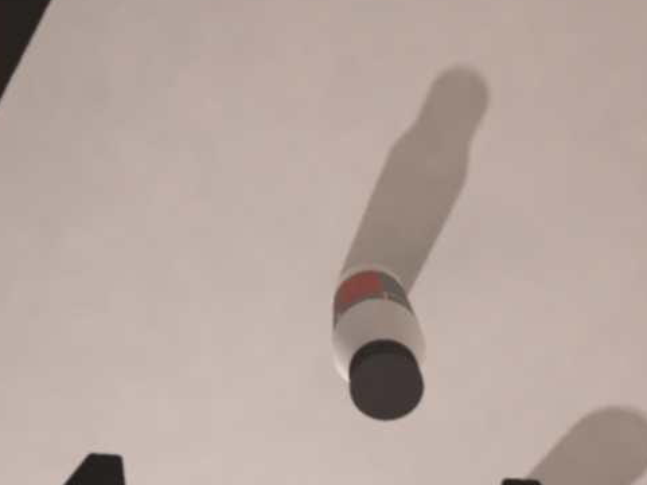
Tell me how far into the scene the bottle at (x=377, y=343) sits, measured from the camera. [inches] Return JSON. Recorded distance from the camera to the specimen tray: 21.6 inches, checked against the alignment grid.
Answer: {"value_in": 7.5}
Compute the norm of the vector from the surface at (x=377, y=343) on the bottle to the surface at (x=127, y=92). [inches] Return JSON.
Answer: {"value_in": 7.8}
